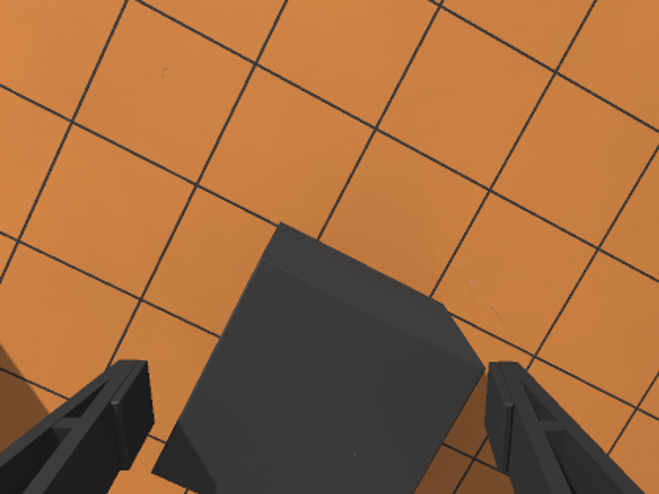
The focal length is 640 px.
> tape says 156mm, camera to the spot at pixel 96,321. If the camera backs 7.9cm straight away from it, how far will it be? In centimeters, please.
23.5cm.
